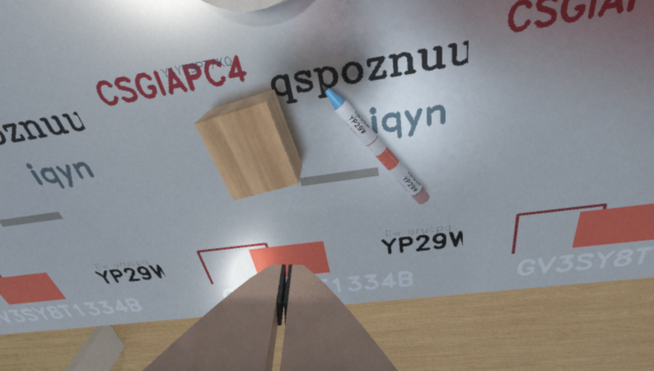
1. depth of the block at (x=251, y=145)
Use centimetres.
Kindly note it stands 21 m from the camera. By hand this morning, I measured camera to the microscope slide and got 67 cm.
21 m can't be right. It looks like about 21 cm.
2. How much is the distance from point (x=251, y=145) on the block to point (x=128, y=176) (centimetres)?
~12 cm
